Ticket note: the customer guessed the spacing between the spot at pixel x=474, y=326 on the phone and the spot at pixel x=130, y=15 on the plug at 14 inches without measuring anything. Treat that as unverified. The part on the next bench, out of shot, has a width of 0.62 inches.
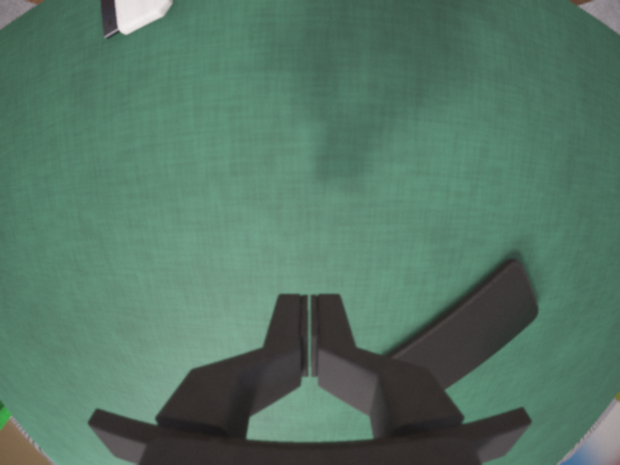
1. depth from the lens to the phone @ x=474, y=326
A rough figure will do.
Roughly 7 inches.
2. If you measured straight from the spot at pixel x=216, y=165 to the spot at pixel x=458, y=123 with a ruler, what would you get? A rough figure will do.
Roughly 5 inches in a straight line.
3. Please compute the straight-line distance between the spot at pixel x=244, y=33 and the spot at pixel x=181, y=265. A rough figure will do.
~5 inches
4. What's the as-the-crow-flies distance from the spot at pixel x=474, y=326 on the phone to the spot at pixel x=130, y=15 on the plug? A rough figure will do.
Straight line: 11 inches.
